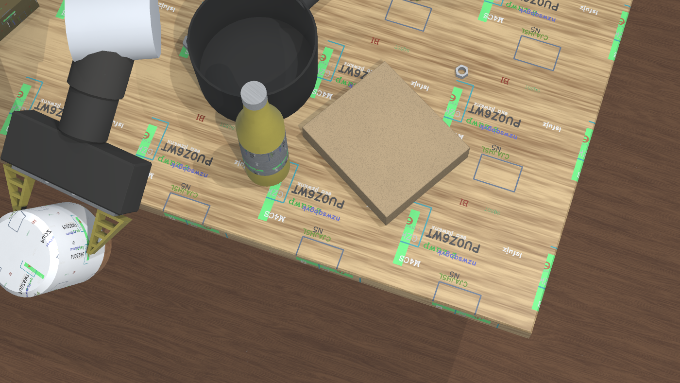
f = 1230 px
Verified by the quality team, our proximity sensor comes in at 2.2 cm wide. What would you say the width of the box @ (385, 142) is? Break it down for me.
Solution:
Depth ~ 161.2 cm
Opposite edges: (342, 95), (429, 188)
Size in the image = sqrt((429 - 342)**2 + (188 - 95)**2) = 127 px
Actual size = depth * size in the image / focal length = 161.2 * 127 / 1230 = 16.6 cm
